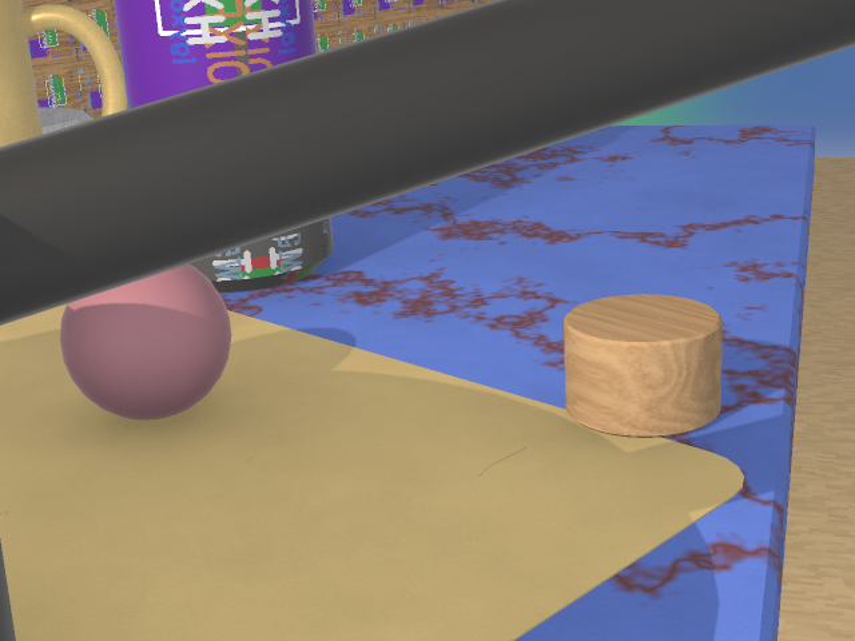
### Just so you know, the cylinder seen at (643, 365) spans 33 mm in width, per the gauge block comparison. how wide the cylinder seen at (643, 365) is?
33 mm

